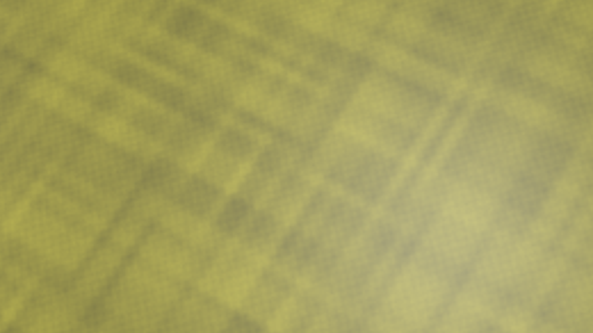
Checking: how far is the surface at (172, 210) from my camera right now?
315 mm

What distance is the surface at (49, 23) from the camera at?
345 mm

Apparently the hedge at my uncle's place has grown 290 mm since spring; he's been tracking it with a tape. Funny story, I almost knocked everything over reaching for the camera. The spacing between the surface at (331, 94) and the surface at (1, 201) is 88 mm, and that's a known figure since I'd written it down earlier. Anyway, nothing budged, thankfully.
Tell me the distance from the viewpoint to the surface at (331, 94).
337 mm

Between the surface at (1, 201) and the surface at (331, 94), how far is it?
88 mm

